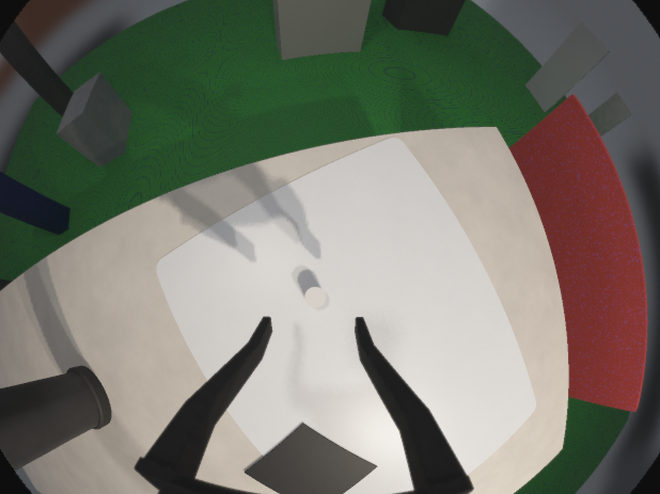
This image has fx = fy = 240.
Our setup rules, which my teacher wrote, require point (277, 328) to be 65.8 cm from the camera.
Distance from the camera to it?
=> about 21.2 cm
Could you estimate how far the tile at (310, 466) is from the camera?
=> about 18 cm
